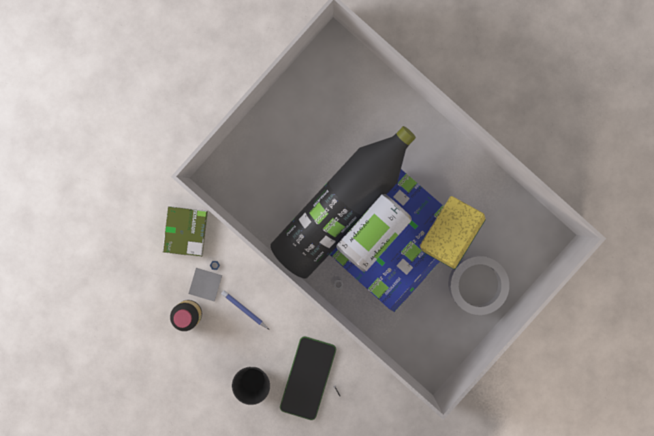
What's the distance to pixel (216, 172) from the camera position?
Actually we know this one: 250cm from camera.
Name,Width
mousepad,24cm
250cm
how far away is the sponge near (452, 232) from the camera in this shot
236cm
